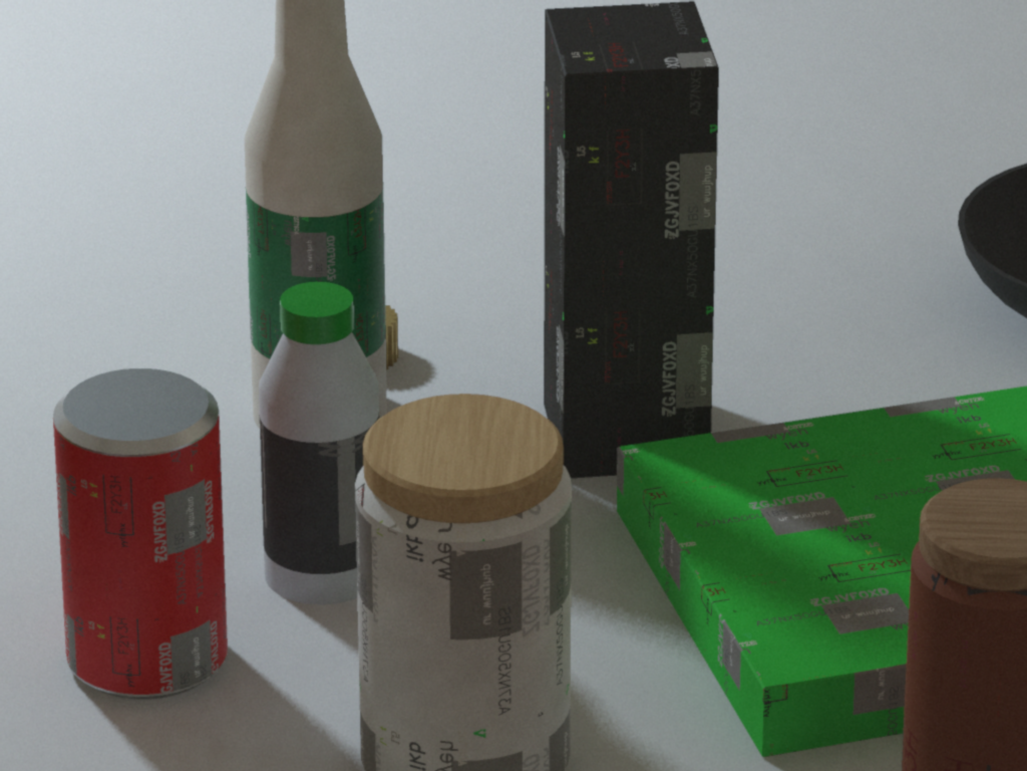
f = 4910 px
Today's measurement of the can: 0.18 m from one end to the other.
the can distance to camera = 2.61 m
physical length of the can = 0.18 m
